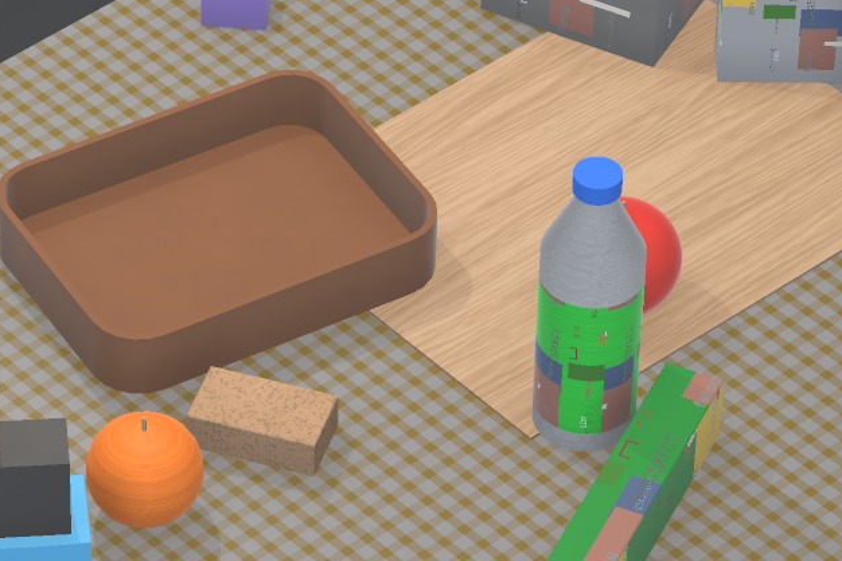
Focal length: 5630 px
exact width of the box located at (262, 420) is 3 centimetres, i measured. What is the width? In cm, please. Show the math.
Actual span: about 3.0 cm (from the question)
Answer: 3.0 cm
